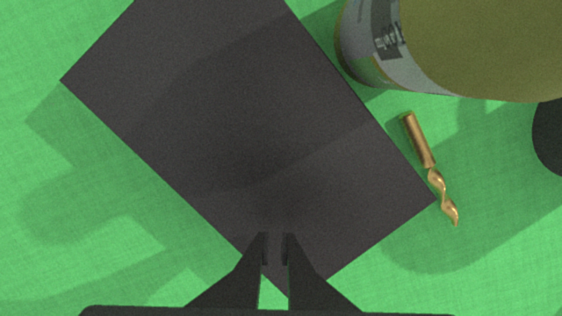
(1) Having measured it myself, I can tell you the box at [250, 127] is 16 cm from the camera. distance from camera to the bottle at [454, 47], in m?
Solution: 0.076
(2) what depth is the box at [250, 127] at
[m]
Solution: 0.16
